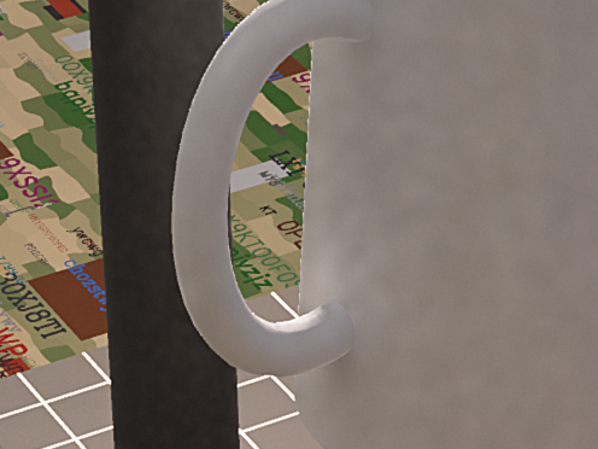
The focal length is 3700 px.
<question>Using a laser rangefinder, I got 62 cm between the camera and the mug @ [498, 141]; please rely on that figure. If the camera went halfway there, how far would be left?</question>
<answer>31 cm</answer>
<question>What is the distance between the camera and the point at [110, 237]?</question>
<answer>about 75.5 cm</answer>
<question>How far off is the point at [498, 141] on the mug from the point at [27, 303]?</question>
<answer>about 159 cm</answer>
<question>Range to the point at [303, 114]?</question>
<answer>about 237.8 cm</answer>
